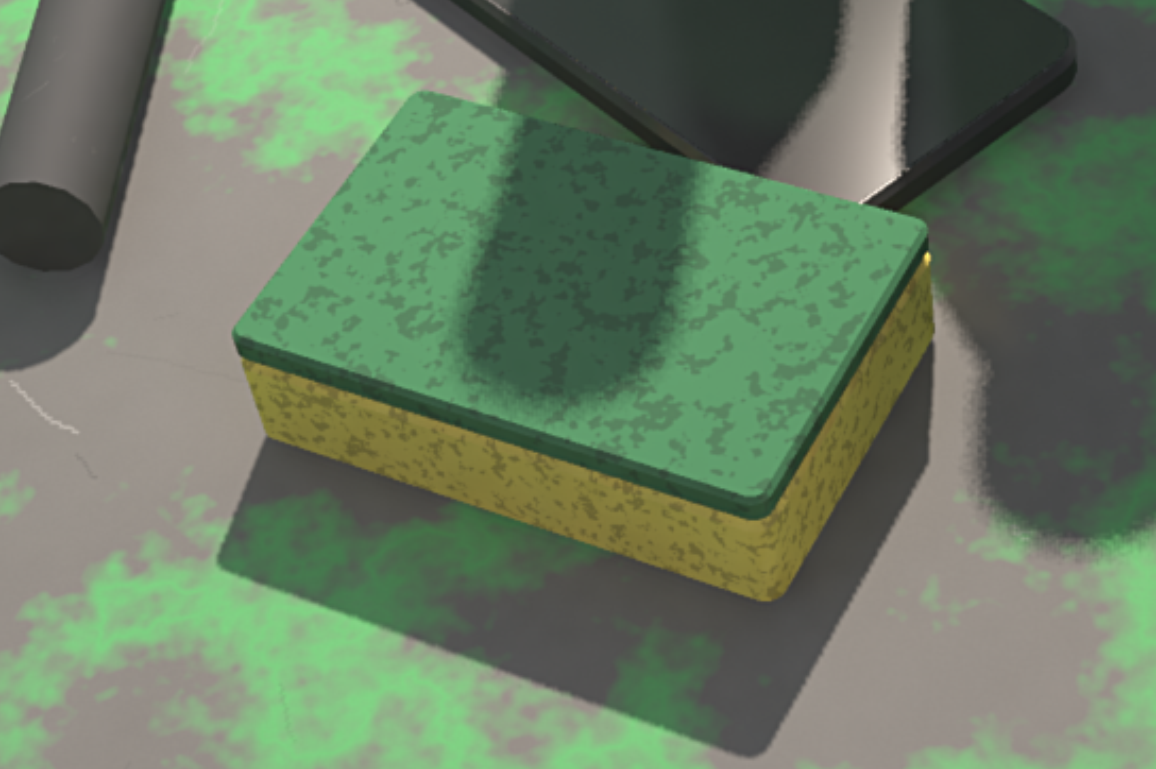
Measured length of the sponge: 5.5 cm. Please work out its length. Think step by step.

Actual span ~ 5.5 cm, as given
Answer: 5.5 cm
